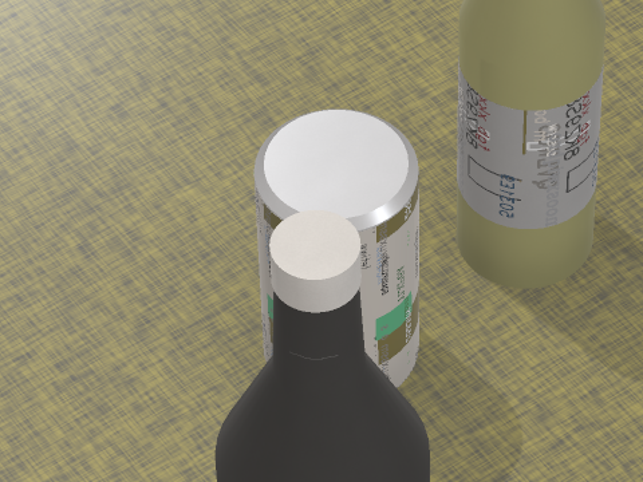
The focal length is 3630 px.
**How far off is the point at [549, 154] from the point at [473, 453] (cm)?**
13

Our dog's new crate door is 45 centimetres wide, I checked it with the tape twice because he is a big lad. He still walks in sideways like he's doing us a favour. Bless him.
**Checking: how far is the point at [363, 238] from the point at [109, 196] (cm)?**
20

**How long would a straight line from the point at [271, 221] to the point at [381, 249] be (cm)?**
5

